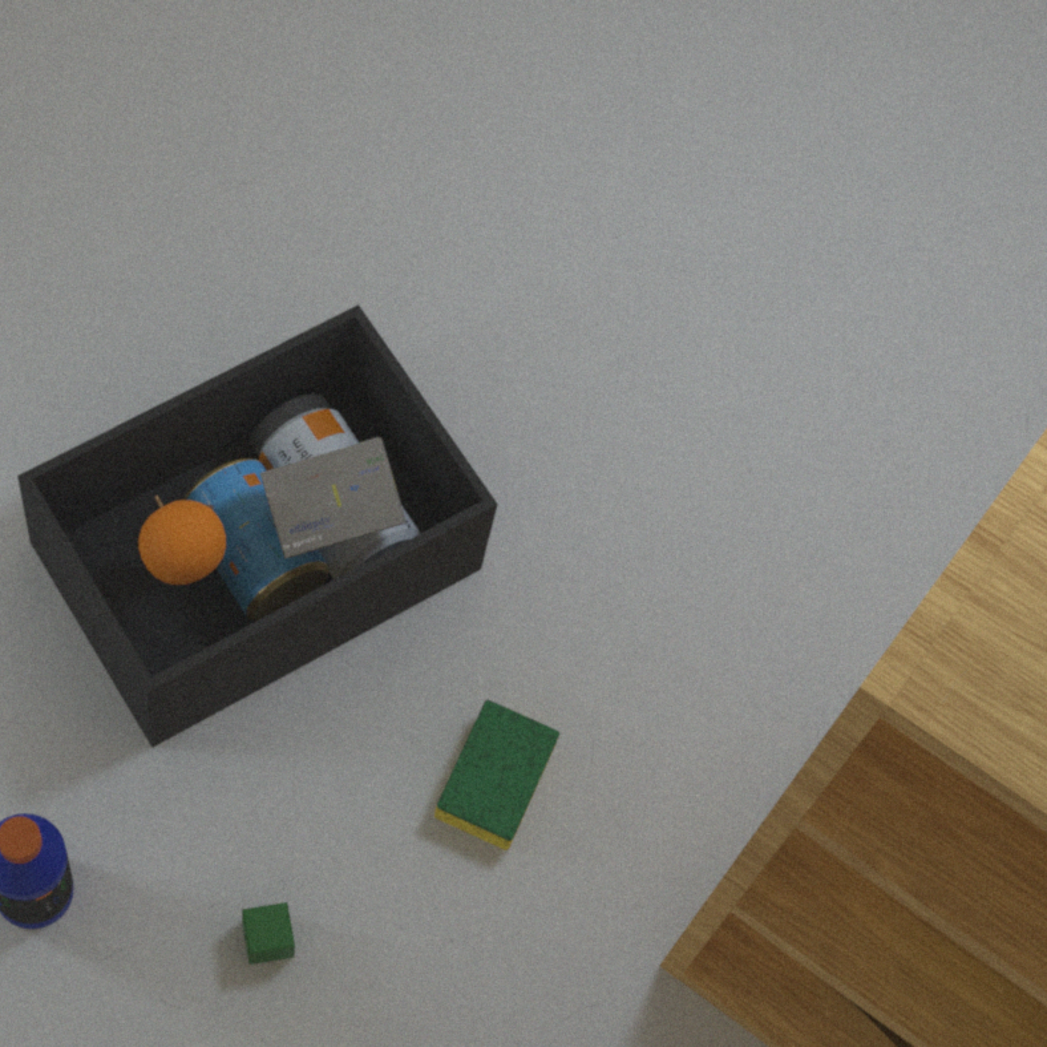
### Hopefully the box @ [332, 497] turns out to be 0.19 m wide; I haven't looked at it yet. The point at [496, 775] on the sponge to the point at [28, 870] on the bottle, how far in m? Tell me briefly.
roughly 0.36 m

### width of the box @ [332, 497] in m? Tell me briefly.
0.09 m, roughly.

